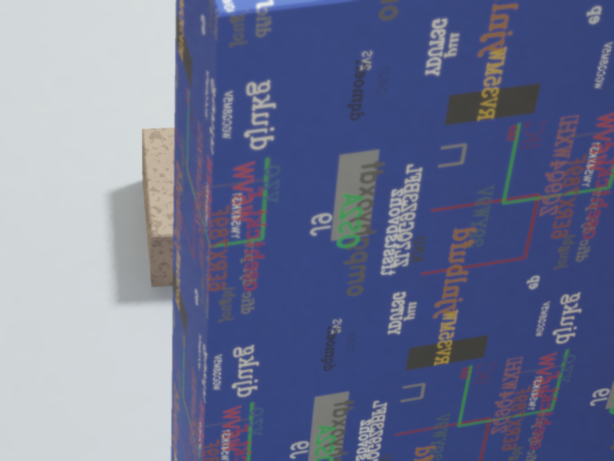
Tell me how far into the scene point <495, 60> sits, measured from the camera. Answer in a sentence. It's 505 mm away.
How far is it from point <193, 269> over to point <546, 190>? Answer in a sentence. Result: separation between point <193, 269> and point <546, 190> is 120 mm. It comes to 120 mm.
